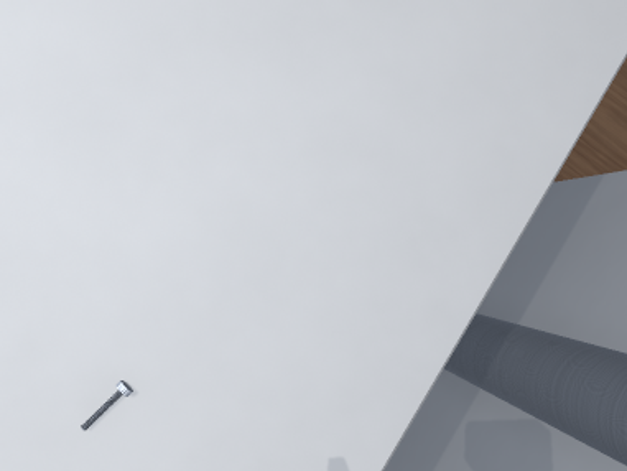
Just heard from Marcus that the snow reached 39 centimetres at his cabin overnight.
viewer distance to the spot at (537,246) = 85.3 centimetres
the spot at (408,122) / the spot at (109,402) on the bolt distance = 18.4 centimetres
